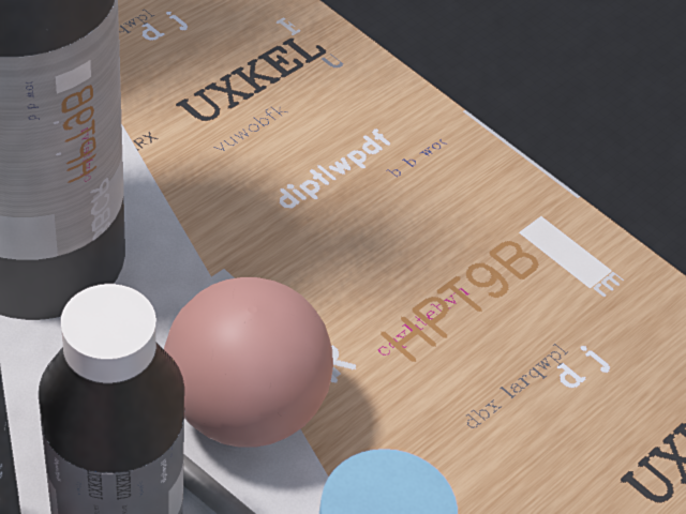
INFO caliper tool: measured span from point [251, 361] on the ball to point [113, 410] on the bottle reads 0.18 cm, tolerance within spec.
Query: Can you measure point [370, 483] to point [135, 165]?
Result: approx. 39.3 cm
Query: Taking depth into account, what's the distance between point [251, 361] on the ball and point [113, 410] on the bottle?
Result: Roughly 8.2 cm. The 0.18 cm figure must have the wrong number or unit.
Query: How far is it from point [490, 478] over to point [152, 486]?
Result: approx. 15.4 cm
